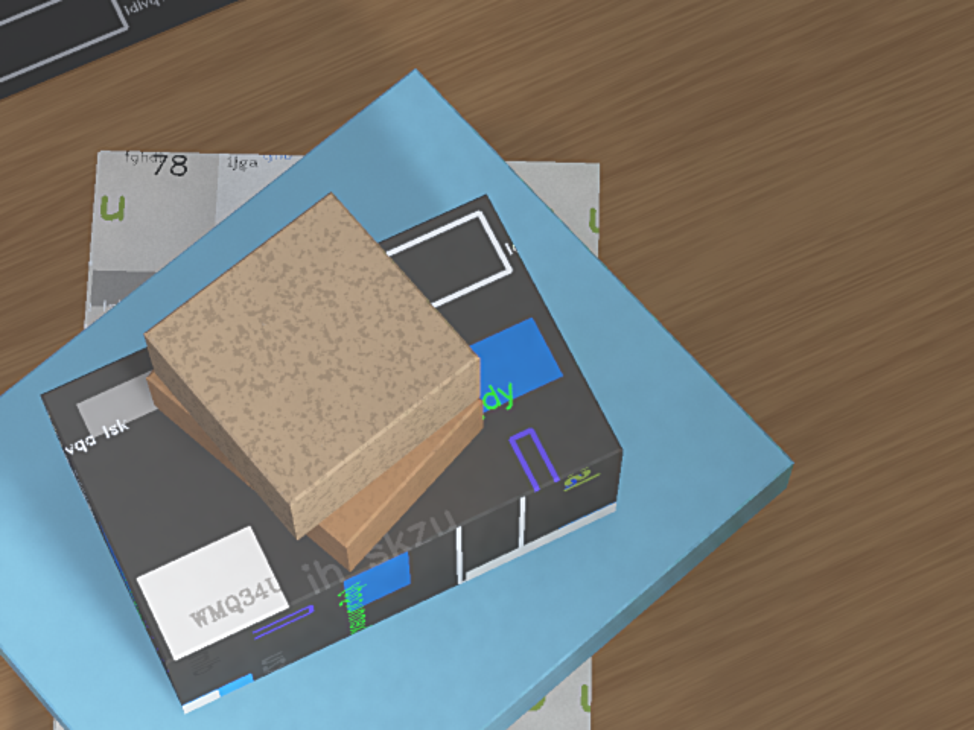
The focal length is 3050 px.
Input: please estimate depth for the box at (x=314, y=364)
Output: 78.7 centimetres
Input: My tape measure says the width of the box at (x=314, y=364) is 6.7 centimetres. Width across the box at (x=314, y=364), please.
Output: 6.7 centimetres
